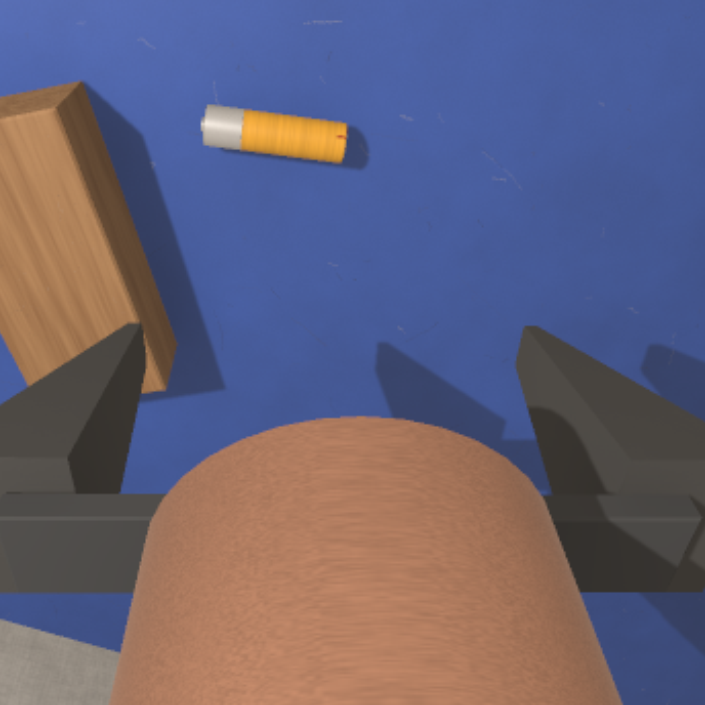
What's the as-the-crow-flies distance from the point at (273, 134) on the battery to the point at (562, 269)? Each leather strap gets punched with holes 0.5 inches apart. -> approximately 5.3 inches
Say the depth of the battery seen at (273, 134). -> approximately 9.3 inches
